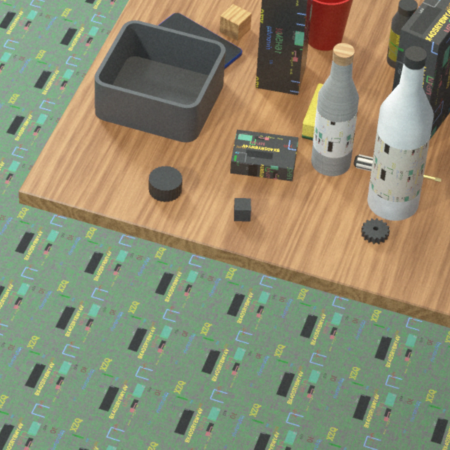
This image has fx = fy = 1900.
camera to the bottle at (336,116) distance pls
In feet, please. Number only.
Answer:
9.1
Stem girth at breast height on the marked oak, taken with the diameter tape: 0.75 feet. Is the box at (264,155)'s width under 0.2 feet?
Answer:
no
